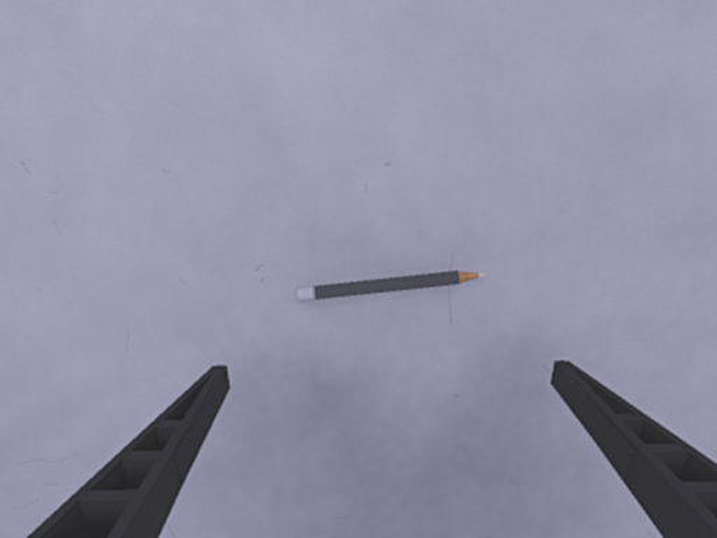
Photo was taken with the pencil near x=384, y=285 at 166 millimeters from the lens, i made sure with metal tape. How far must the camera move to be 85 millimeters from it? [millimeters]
81 millimeters

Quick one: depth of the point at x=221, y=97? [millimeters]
146 millimeters

